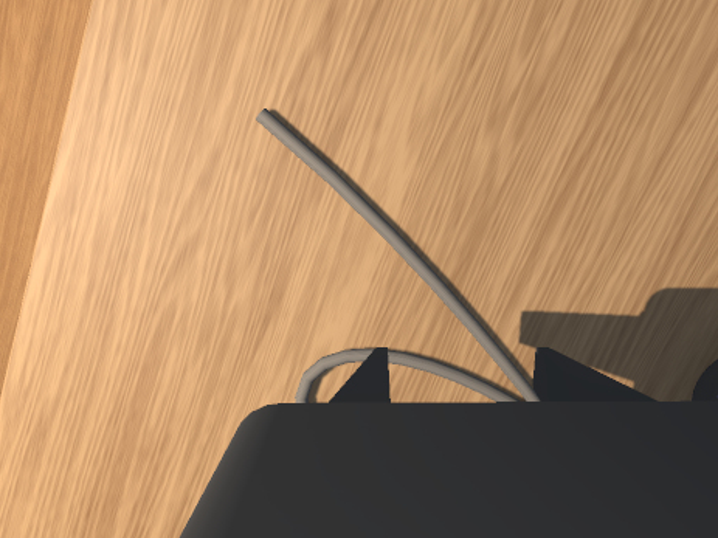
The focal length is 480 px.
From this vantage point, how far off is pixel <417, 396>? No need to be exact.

roughly 24 cm

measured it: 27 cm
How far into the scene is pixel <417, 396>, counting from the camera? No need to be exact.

27 cm

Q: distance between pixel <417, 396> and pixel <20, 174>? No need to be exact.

roughly 100 cm

